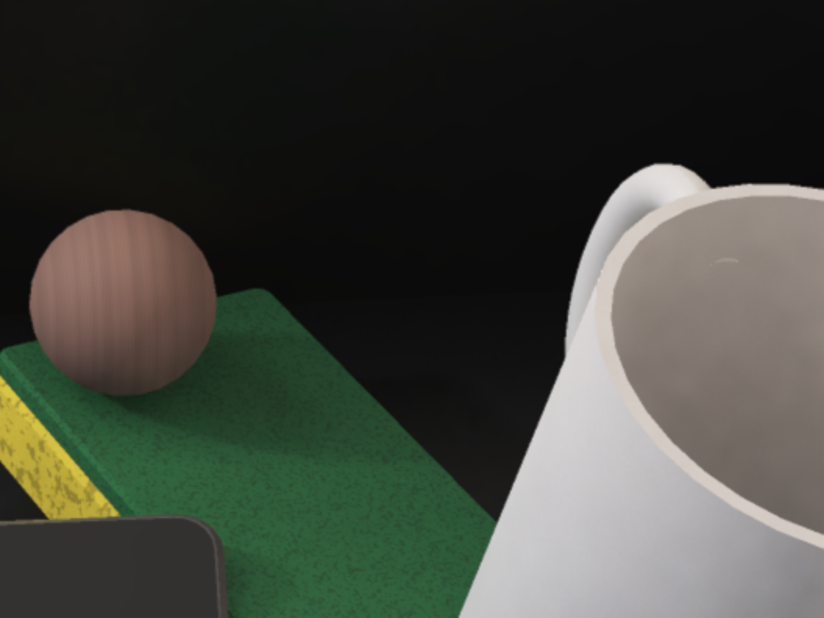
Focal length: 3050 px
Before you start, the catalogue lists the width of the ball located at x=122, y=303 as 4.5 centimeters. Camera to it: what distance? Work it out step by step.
Physical size ≈ 4.5 cm (as stated)
Opposite edges: (30, 303), (216, 303)
Size in pixels = 216 - 30 = 186 px
Distance from the camera = focal length · physical size / size in pixels = 3050 · 4.5 / 186 = 73.8 cm
